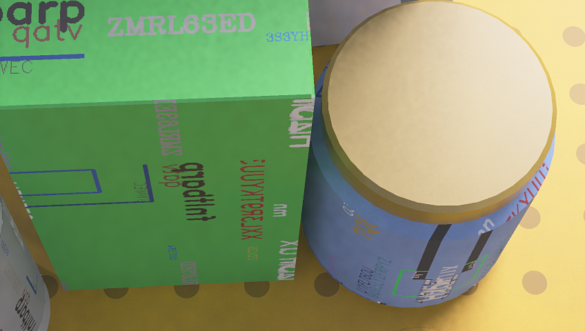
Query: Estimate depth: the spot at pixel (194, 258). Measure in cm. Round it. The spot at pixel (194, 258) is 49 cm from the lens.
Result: 49 cm.
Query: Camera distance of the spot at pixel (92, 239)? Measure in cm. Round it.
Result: 46 cm.
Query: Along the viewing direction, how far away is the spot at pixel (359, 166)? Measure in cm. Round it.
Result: 43 cm.
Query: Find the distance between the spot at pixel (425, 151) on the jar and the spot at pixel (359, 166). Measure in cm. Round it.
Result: 2 cm.
